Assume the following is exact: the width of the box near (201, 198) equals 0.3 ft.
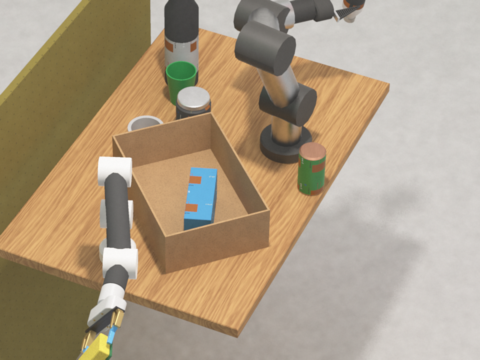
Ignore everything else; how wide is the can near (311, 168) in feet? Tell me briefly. For the can near (311, 168), the width is 0.3 ft.
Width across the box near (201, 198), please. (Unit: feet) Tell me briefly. The physical width of the box near (201, 198) comes out to 0.3 ft.
